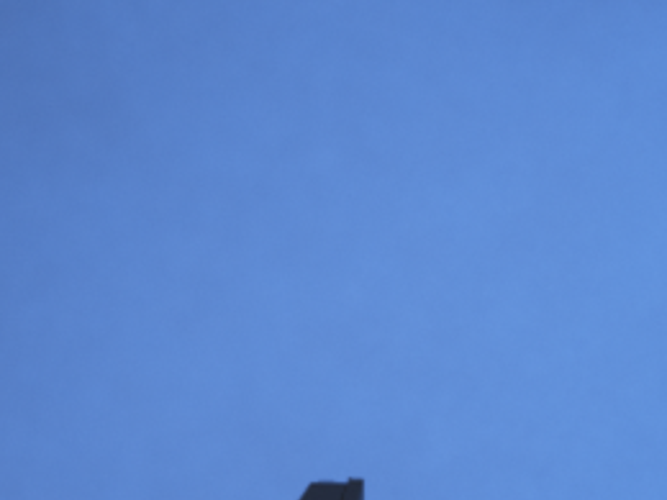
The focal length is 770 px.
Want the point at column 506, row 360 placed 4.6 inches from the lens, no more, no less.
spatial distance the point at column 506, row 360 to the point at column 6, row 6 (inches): 6.5
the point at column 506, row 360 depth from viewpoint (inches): 8.9
